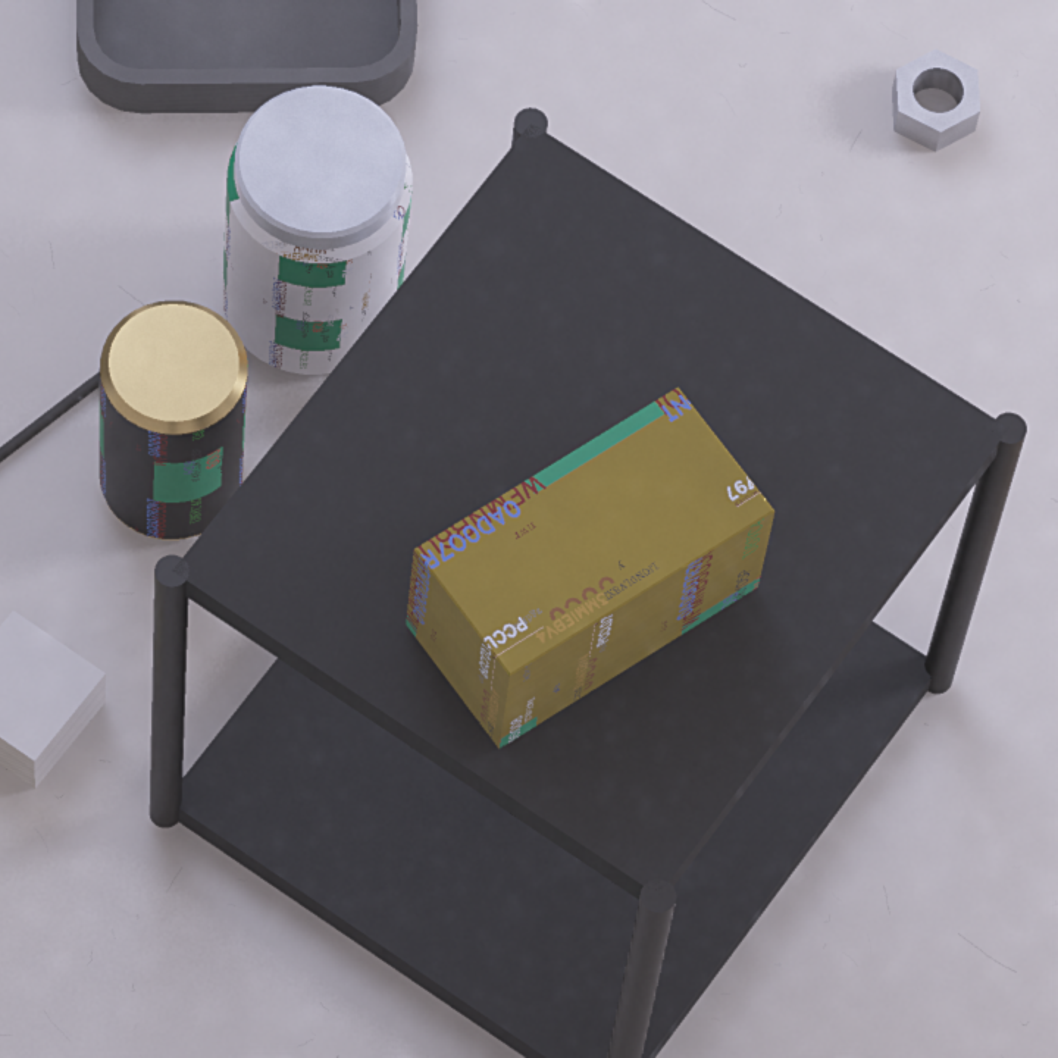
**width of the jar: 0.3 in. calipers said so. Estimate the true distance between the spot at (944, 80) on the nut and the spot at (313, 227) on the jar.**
1.2 feet

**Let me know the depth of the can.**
9.7 feet

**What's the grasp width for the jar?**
It looks closer to 0.3 feet, so I'd double-check that 0.3 in.

